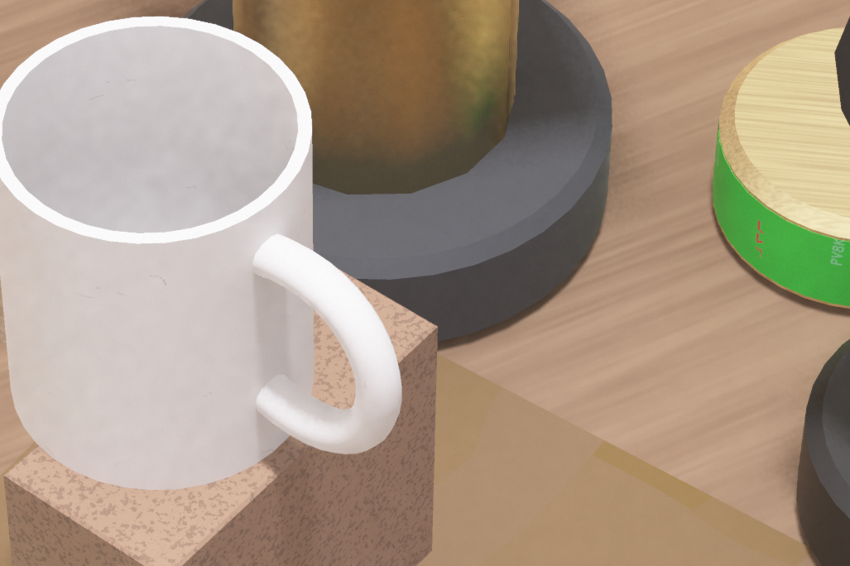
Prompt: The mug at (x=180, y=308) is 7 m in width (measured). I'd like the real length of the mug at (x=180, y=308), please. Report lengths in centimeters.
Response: 10.5 centimeters.

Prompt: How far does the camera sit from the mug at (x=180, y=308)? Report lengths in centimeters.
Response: 83.5 centimeters.

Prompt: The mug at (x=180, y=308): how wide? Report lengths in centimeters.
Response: About 7 centimeters, going by the photo. Is 7 m a typo?

